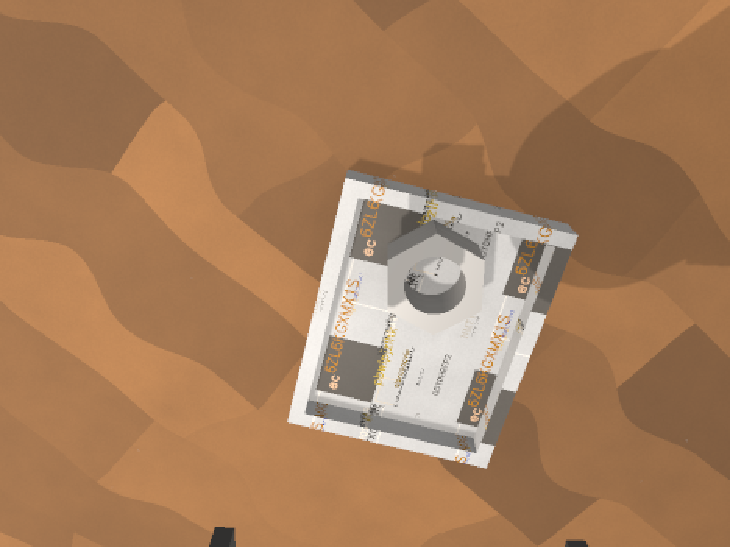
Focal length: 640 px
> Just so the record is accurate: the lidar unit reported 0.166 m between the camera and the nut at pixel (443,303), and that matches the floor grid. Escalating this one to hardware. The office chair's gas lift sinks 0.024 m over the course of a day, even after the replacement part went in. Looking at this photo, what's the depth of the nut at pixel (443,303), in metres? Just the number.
0.166
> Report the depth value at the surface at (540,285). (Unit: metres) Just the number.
0.163
